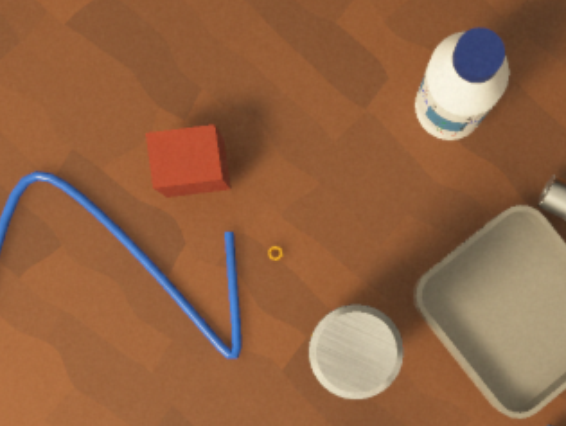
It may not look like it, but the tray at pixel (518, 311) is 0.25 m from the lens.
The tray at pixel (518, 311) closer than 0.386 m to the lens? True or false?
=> True.
